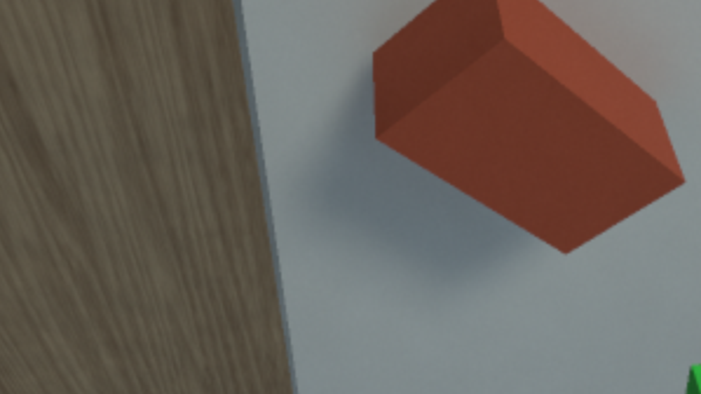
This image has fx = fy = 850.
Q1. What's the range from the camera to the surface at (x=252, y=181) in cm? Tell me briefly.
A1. It's 119.3cm away.

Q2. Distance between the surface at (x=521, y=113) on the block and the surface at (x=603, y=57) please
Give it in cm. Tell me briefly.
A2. My estimate is 3.4cm.

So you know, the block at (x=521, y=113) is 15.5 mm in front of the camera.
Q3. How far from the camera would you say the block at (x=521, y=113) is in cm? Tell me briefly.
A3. Roughly 15.5cm. The 15.5 mm figure must have the wrong number or unit.

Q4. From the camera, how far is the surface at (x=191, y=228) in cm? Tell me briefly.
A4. Maybe 126.9cm.

